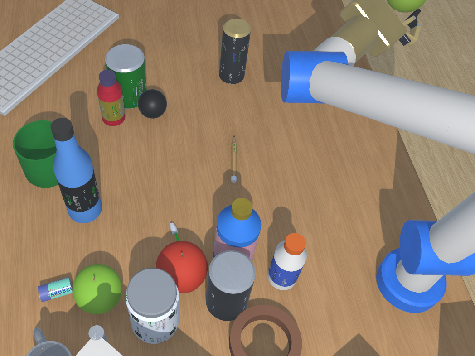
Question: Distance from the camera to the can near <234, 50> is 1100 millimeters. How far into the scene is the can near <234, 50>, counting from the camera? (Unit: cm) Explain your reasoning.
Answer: Depth = 110.0 cm (given)
No estimate is needed, so the answer is 110.0 cm.
